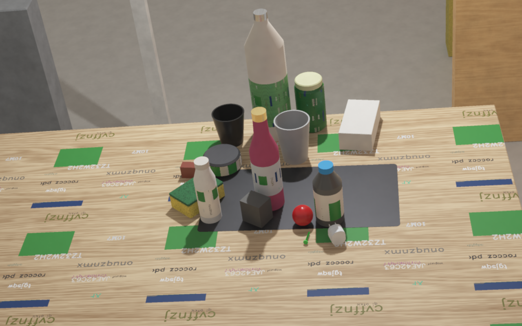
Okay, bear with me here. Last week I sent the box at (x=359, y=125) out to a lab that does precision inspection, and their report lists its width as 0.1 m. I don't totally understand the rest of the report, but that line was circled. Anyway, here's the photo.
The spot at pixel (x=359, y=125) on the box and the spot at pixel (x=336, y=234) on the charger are 0.43 m apart.
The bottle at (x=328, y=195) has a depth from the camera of 2.24 m.
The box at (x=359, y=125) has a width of 0.1 m.
